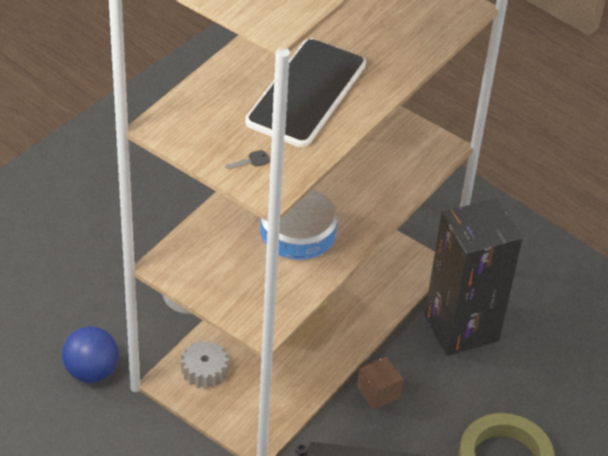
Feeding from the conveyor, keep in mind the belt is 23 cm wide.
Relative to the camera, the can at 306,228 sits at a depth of 173 cm.
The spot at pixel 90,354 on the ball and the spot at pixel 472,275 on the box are 45 cm apart.
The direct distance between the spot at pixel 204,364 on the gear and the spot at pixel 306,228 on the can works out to 25 cm.
